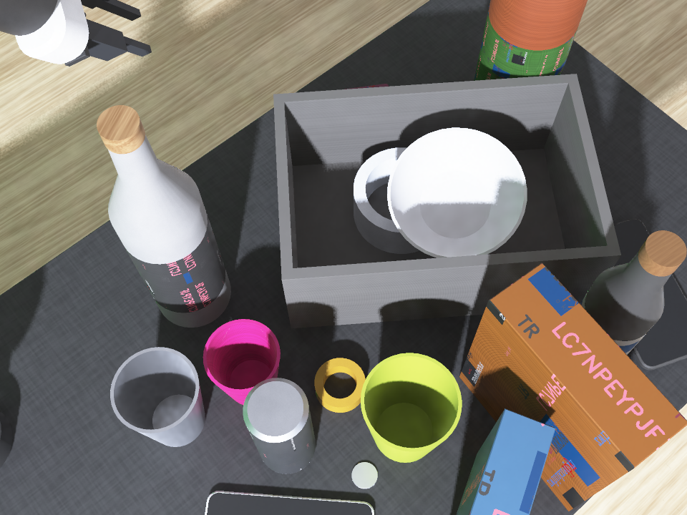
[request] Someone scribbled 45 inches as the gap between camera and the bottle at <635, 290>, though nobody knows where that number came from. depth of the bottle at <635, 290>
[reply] That's 25.2 inches.
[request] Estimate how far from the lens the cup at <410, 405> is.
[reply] The depth is 30.9 inches.
